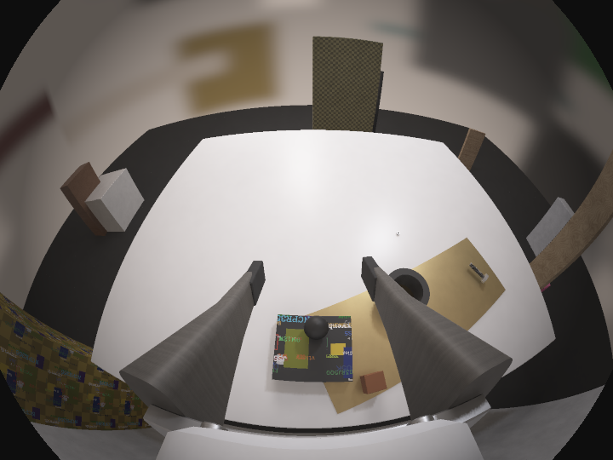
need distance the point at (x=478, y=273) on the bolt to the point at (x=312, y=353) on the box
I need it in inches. That's roughly 19.5 inches.
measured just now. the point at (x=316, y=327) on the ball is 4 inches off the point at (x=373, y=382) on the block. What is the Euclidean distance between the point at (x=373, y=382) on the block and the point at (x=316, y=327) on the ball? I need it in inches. 4 inches
